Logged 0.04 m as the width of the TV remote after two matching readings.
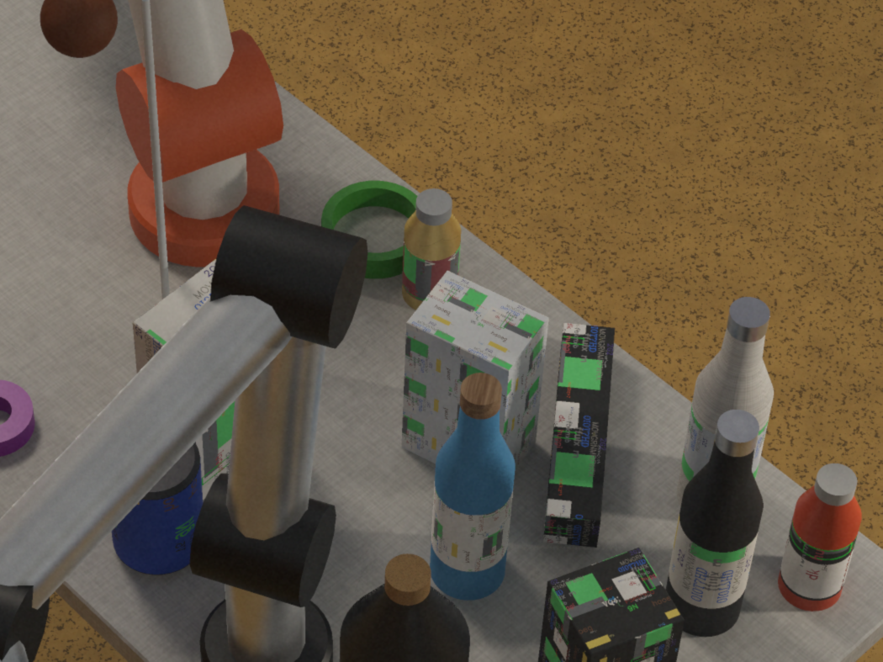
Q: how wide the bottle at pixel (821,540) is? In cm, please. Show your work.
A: Distance ~ 199.5 cm
Edge pixels: (789, 528), (854, 545)
Span in pixels = sqrt((854 - 789)**2 + (545 - 528)**2) = 67 px
Focal length ~ 2620 px
Physical span = distance * span in pixels / focal length = 199.5 * 67 / 2620 = 5.1 cm
